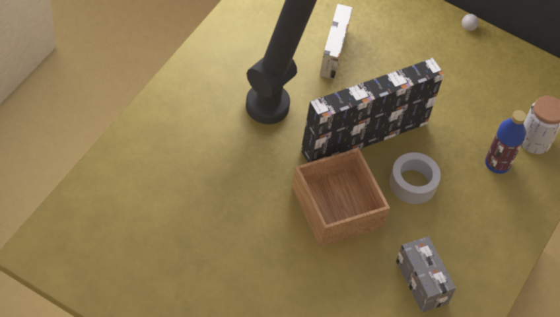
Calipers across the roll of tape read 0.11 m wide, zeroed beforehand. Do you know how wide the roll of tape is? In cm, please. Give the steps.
Real span = 11.0 cm, as given
Answer: 11.0 cm
